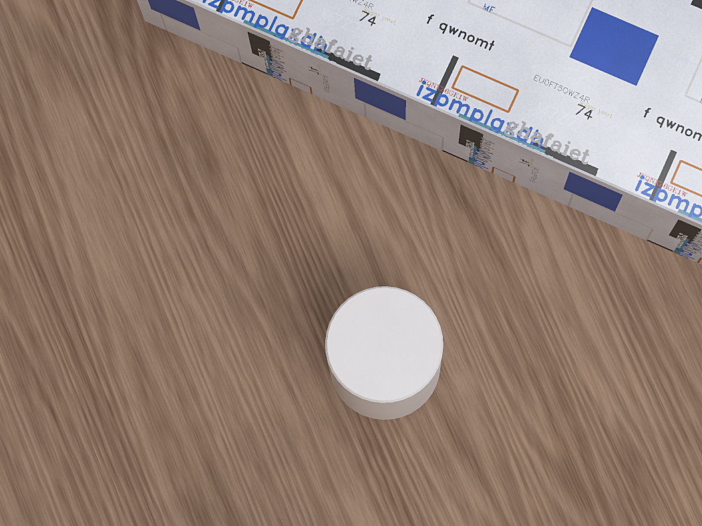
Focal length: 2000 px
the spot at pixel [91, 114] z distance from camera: 828 millimeters
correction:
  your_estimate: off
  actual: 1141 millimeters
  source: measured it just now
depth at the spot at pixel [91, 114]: 1141 millimeters
